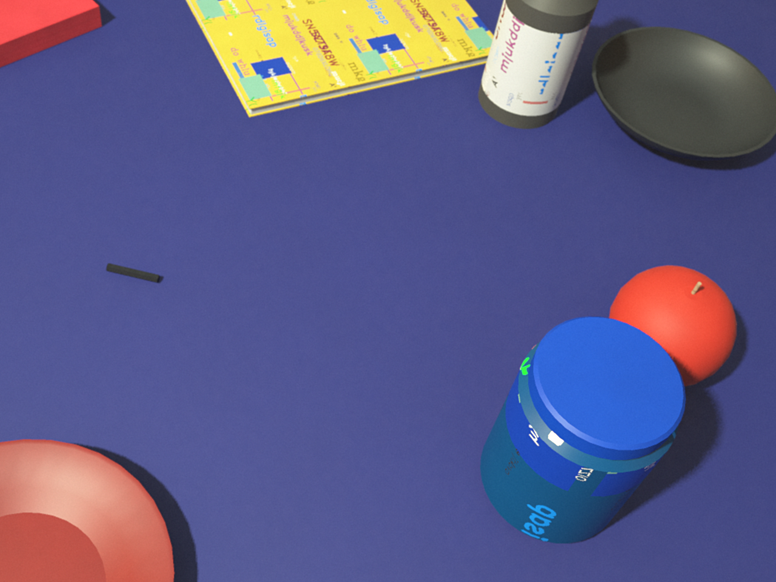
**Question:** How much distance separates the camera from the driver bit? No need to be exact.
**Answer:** 0.64 meters.

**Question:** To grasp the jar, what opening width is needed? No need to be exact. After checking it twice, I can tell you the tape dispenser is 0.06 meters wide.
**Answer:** 0.08 meters.

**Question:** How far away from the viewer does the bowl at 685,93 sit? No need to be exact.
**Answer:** 0.83 meters.

